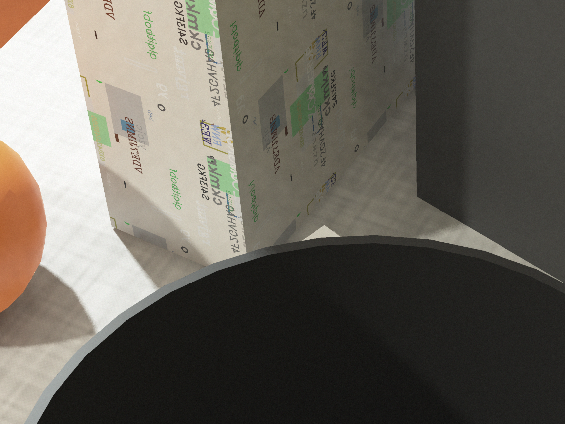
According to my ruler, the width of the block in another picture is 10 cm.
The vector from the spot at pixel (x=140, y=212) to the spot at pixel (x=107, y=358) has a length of 14.8 cm.
